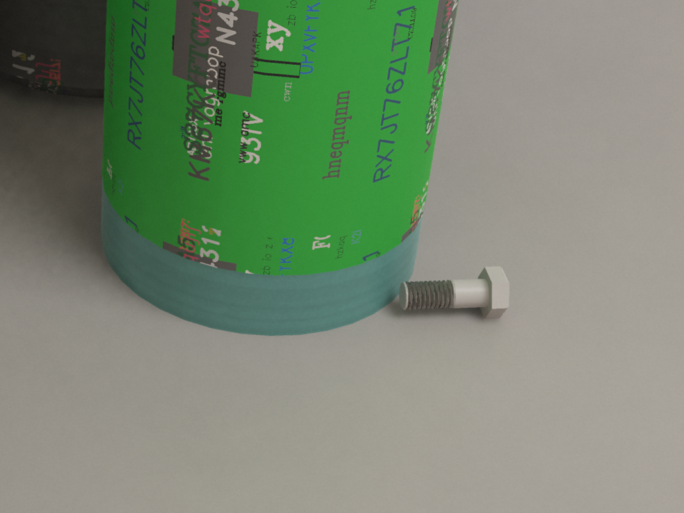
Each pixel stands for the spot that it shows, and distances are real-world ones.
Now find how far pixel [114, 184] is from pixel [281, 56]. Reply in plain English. 2.2 inches or so.
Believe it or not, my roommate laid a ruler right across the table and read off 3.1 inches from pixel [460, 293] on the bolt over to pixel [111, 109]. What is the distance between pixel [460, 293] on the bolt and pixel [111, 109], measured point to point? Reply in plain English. From what you told me, 3.1 inches.
